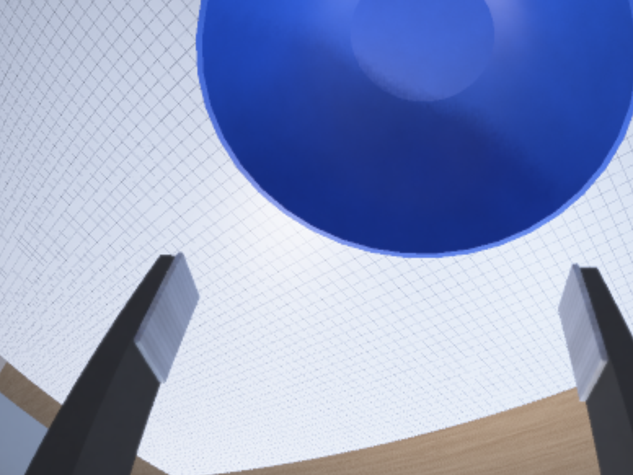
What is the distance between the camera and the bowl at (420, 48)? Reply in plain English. Somewhere near 0.228 m.
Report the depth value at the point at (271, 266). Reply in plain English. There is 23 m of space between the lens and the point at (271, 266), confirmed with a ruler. I think there's been a mix-up: it looks like 0.358 m, not 23 m.
